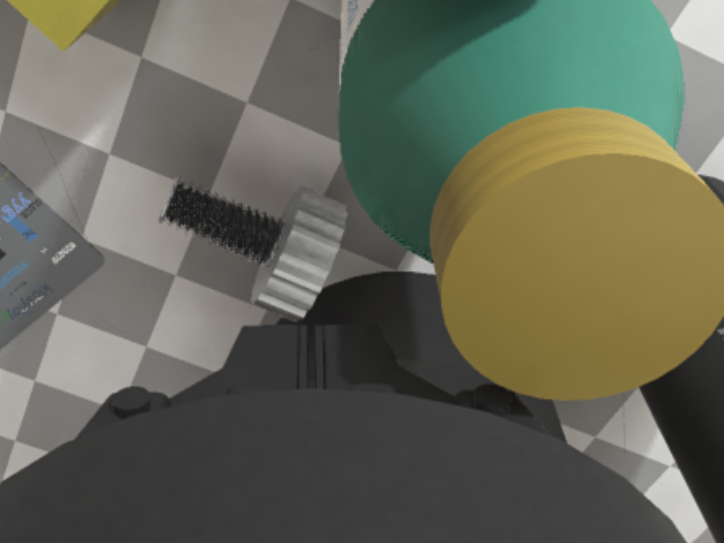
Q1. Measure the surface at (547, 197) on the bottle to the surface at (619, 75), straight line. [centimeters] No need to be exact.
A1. 3 cm

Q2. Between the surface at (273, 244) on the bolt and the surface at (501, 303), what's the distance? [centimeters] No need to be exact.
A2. 15 cm

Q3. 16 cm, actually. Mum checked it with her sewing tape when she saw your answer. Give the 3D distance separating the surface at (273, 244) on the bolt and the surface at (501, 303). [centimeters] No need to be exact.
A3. 16 cm

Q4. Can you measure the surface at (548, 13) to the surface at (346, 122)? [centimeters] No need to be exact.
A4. 4 cm

